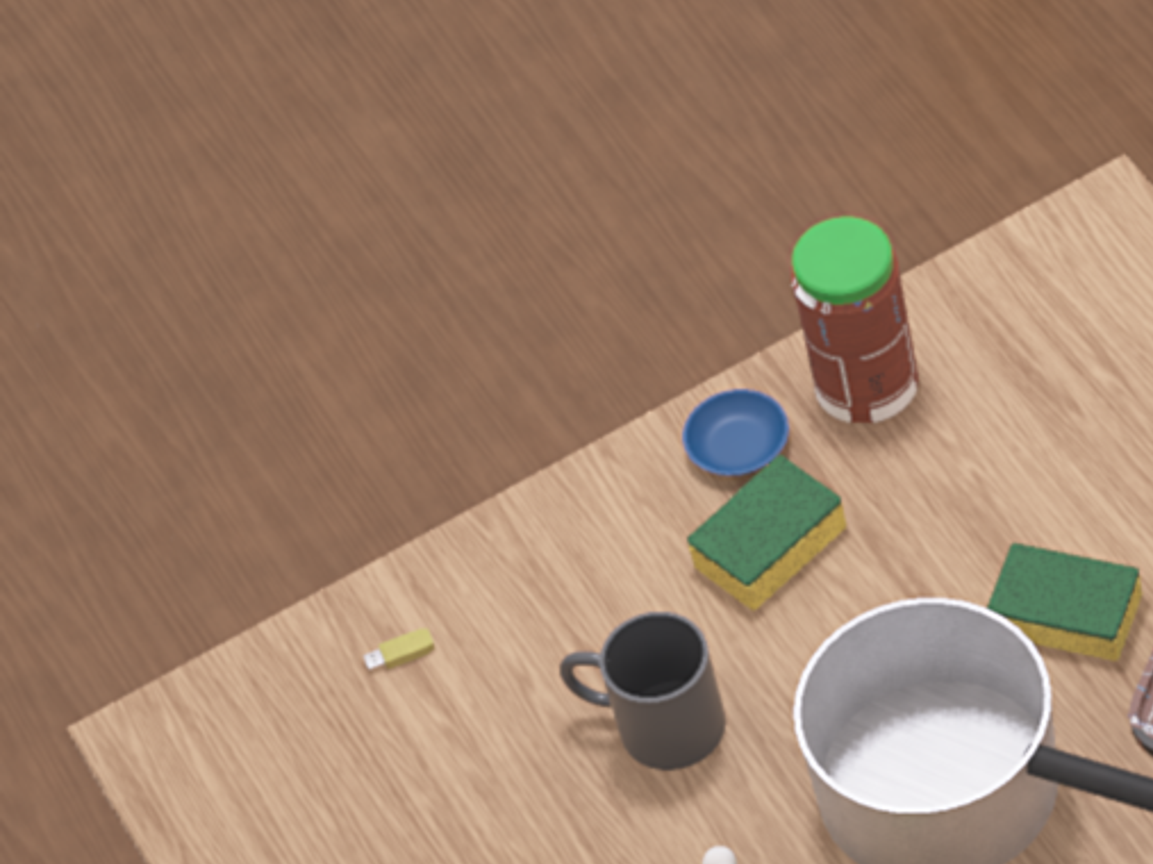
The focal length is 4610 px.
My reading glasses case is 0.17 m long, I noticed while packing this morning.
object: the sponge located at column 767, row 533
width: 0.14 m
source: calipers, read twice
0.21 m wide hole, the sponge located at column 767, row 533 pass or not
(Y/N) Y.
